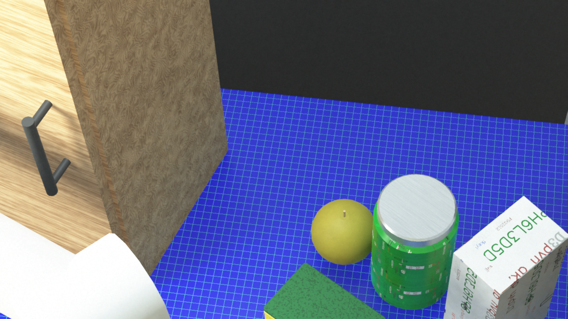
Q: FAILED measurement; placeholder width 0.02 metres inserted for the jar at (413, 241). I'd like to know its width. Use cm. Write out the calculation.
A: Distance from the camera ≈ 127.8 cm
Edge pixels: (372, 240), (455, 243)
Span in the image = √((455 − 372)² + (243 − 240)²) = 83 px
Focal length ≈ 1260 px
Physical span = distance from the camera × span in the image ÷ focal length = 127.8 × 83 ÷ 1260 = 8.4 cm
